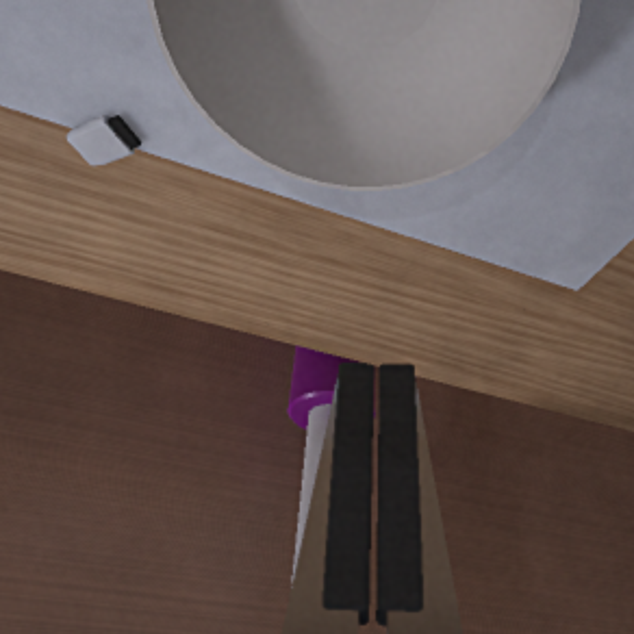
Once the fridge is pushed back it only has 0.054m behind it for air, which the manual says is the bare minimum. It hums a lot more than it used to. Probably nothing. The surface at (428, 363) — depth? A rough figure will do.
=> 0.55m
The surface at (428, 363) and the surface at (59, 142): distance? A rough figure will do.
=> 0.36m
